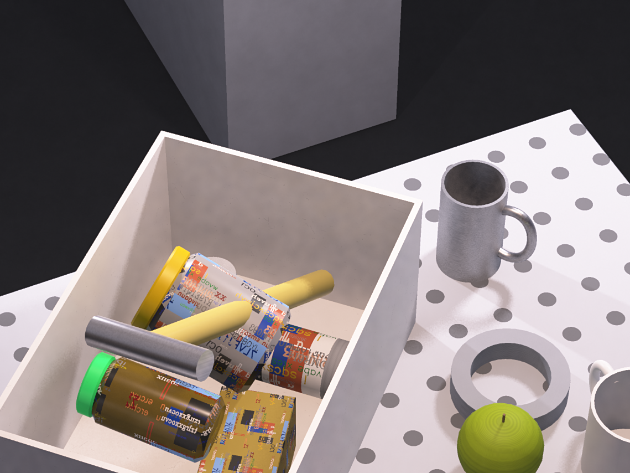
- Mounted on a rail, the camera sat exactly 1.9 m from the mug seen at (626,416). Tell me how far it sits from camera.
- 1.9 m
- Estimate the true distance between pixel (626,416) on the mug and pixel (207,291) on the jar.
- 0.4 m
